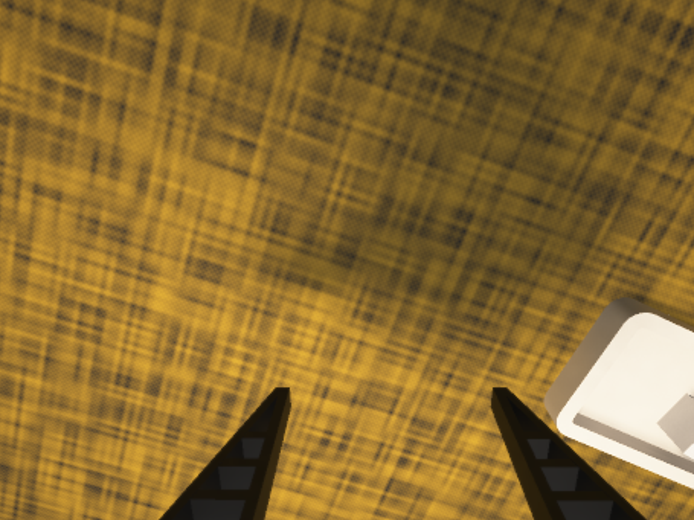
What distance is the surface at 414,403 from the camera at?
Approximately 22.3 cm
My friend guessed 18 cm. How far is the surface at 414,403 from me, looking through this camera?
Approximately 22.3 cm
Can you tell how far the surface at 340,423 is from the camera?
Approximately 22.9 cm
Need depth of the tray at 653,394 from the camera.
Approximately 21.3 cm
